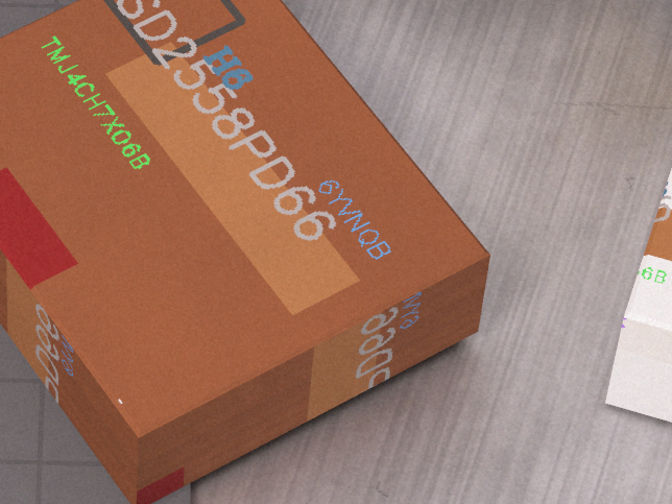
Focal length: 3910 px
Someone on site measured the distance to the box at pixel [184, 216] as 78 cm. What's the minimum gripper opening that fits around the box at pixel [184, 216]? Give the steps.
Distance from the camera ≈ 78.0 cm (your figure)
Opposite edges: (9, 336), (353, 88)
Size in the image = √((353 - 9)² + (336 - 88)²) = 424 px
Physical size = distance from the camera · size in the image / focal length = 78.0 · 424 / 3910 = 8.5 cm
